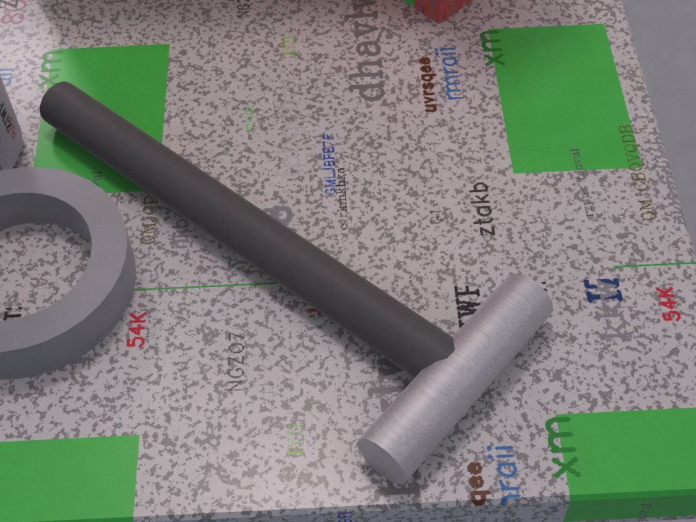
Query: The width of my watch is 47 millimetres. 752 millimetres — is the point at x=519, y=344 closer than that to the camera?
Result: Yep
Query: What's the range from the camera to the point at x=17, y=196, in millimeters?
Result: 547 millimetres
